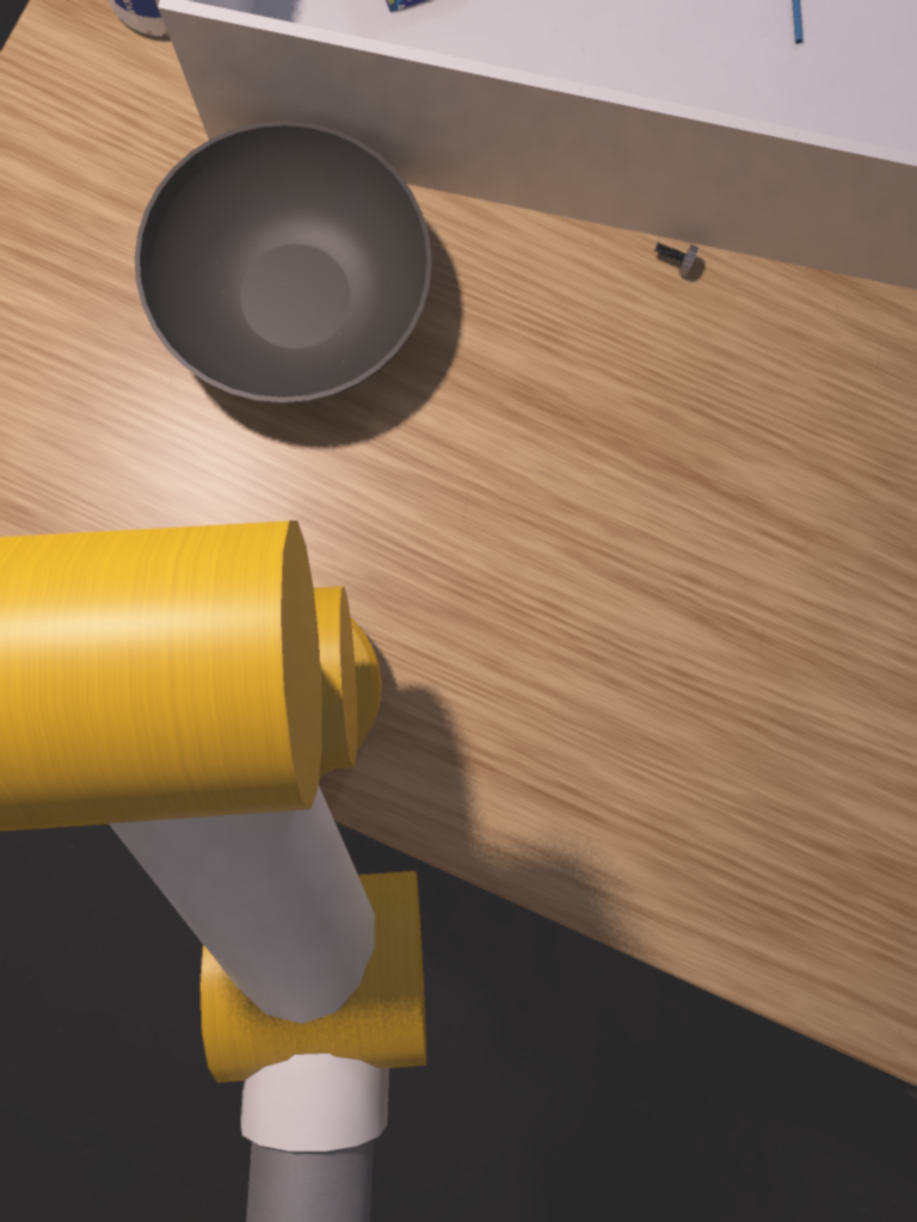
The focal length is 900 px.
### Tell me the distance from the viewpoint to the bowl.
Maybe 60.2 centimetres.

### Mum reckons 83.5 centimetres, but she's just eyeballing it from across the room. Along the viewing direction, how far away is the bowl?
The camera is 60.2 centimetres from the bowl.

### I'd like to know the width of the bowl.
Close to 17.8 centimetres.

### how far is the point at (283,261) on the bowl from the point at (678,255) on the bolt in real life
26.5 centimetres

